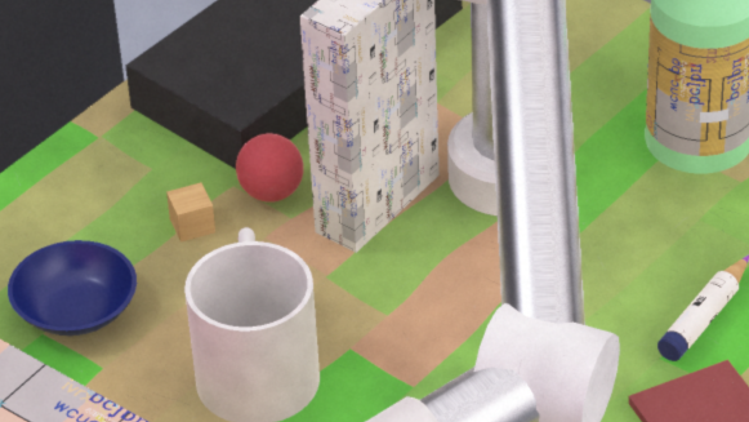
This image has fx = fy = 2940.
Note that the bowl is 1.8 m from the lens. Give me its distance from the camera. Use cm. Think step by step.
Depth ~ 180.0 cm (your figure)
There's nothing to calculate: the depth is 180.0 cm.
